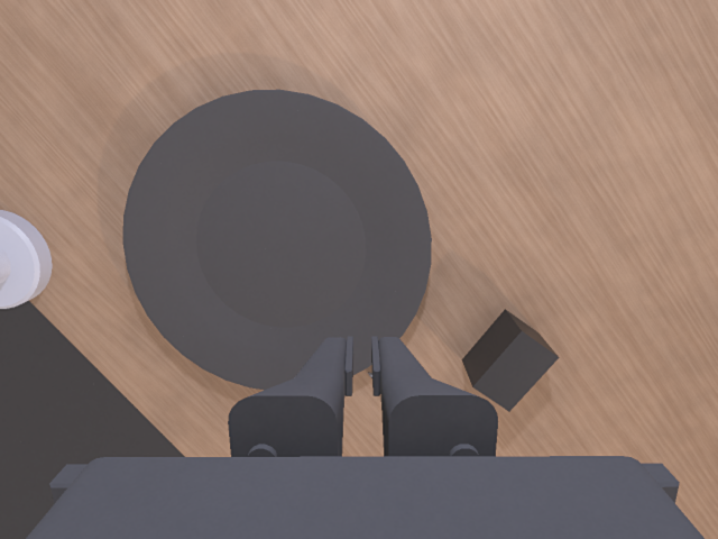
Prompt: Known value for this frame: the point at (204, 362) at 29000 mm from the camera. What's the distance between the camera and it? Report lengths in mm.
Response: About 450 mm, going by the photo. Is 29000 mm a typo?

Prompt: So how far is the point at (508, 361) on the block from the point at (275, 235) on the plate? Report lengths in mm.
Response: around 231 mm

